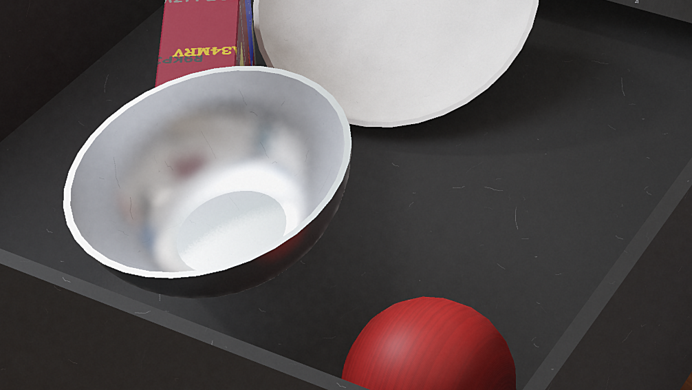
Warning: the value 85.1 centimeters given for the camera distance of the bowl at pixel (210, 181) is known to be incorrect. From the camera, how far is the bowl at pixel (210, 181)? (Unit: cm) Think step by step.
Physical size ~ 12.6 cm
Endpoints: (83, 248), (345, 117)
Size in pixels = sqrt((345 - 83)**2 + (248 - 117)**2) = 293 px
Focal length ~ 1990 px
Distance = focal length * physical size / size in pixels = 1990 * 12.6 / 293 = 85.6 cm
